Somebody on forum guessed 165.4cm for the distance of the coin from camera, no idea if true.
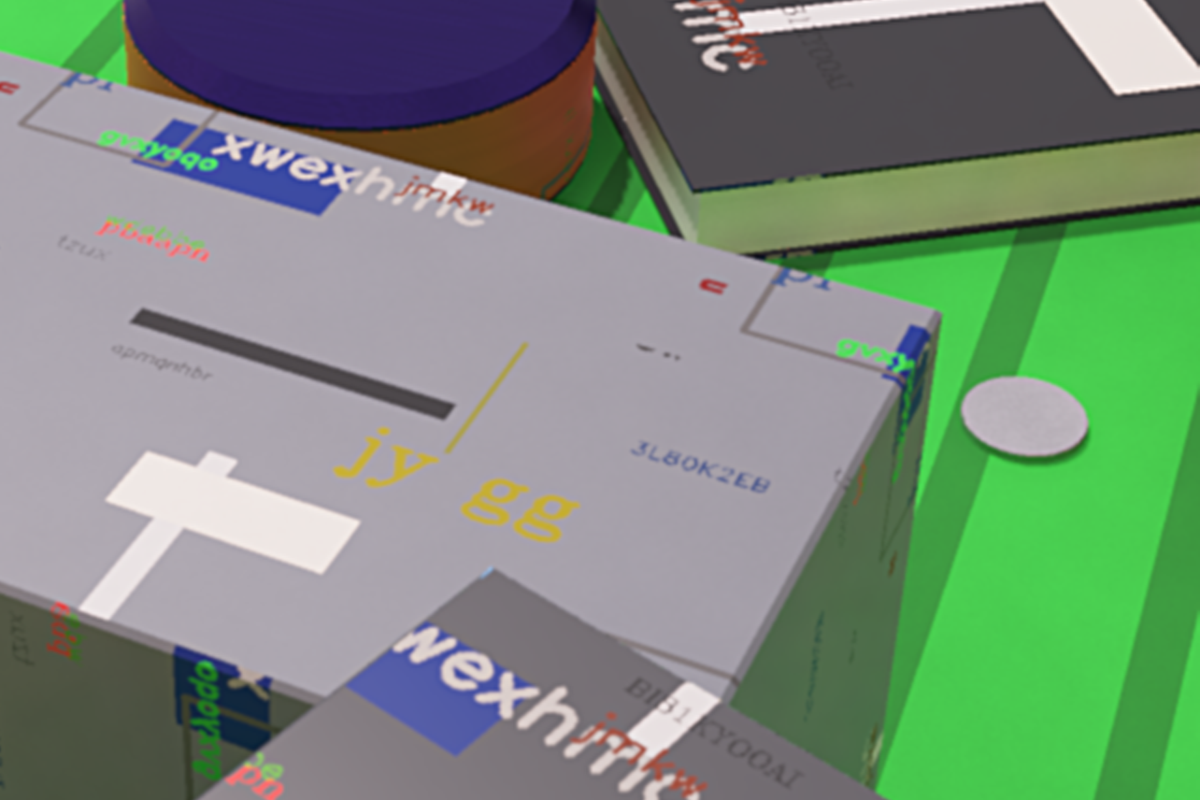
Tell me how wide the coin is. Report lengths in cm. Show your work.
Distance ≈ 47.1 cm
Edge pixels: (961, 409), (1086, 430)
Apparent size = √((1086 - 961)² + (430 - 409)²) = 127 px
Focal length ≈ 2920 px
True size = distance × apparent size / focal length = 47.1 × 127 / 2920 = 2.0 cm
